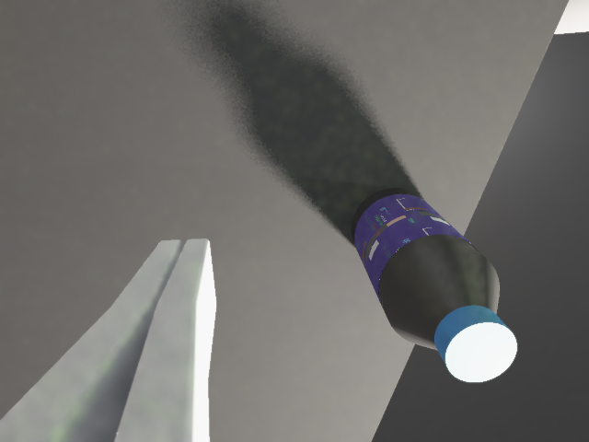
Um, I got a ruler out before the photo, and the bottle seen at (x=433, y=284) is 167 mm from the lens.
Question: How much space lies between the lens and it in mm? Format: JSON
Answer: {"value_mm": 167}

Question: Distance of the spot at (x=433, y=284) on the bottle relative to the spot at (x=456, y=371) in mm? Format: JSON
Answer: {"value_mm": 32}

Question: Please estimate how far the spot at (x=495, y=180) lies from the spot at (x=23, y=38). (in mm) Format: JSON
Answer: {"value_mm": 918}

